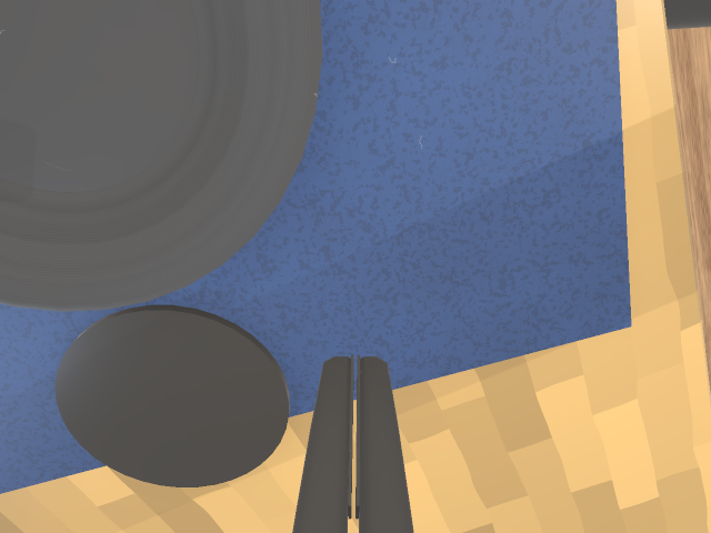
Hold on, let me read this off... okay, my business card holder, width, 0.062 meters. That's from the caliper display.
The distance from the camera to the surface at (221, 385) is 0.192 meters.
